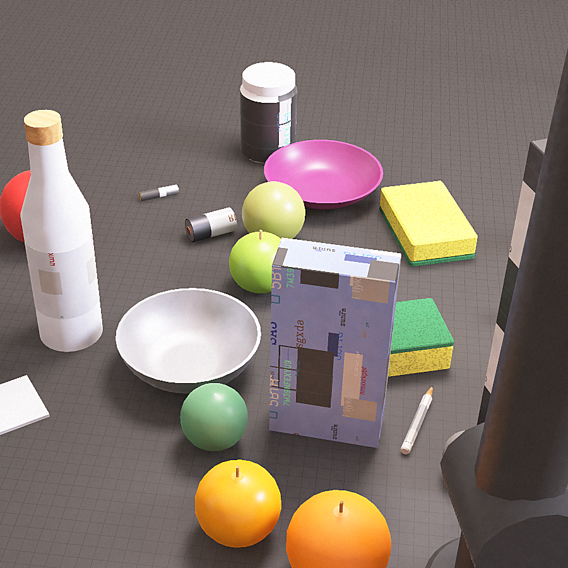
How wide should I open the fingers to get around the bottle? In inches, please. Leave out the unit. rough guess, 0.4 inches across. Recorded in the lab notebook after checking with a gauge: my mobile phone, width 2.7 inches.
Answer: 2.3
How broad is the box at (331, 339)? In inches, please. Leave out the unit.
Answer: 3.8
